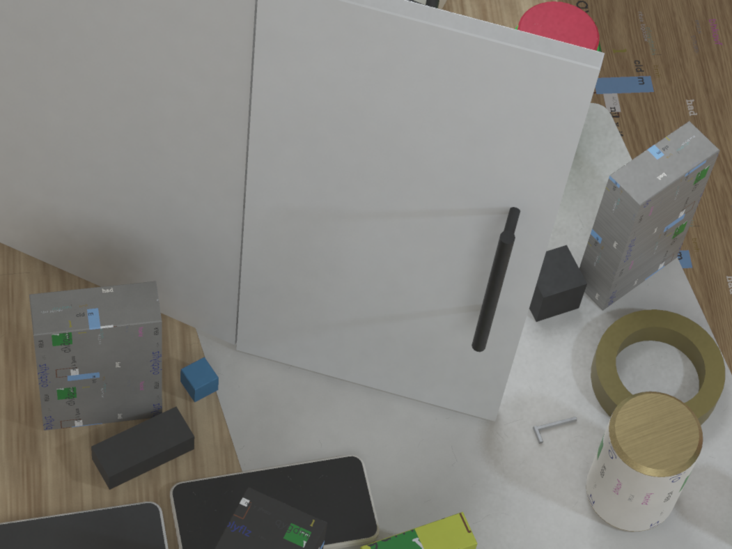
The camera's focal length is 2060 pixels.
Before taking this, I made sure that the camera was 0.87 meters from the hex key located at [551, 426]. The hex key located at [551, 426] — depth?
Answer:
No need to estimate: it's 0.87 meters.
